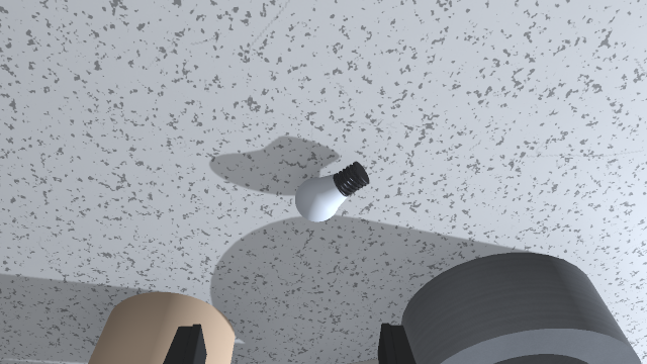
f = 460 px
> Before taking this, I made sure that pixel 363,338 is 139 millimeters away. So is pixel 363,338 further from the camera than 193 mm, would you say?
No.
